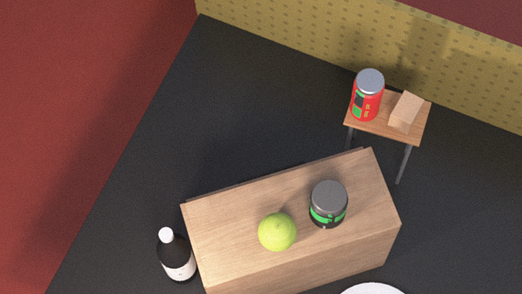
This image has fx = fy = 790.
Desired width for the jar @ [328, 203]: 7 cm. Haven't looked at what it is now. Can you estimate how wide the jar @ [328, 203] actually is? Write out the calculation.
Distance from the camera ≈ 158.9 cm
Opposite edges: (310, 201), (346, 206)
Size in the image = √((346 − 310)² + (206 − 201)²) = 36 px
True size = distance from the camera × size in the image / focal length = 158.9 × 36 / 790 = 7.2 cm
